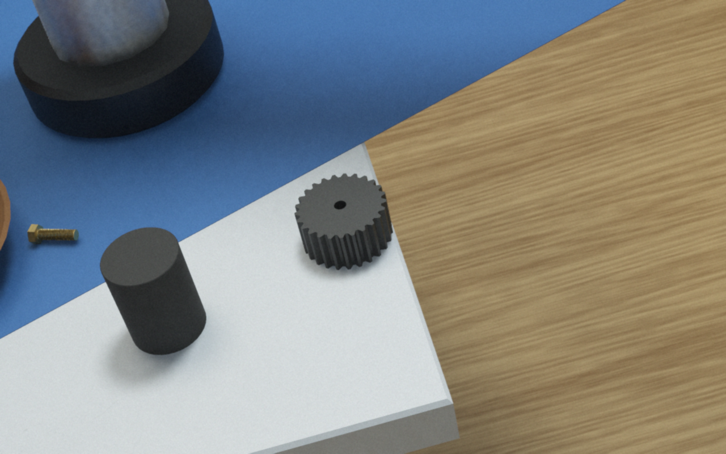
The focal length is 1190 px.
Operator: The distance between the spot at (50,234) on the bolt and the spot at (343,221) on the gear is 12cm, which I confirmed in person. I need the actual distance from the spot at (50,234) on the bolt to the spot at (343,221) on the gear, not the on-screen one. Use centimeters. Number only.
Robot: 12
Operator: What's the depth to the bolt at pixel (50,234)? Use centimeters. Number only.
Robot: 45.9
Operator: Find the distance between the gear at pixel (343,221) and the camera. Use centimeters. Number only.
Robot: 42.1
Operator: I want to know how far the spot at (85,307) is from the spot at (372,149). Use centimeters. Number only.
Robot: 79.7
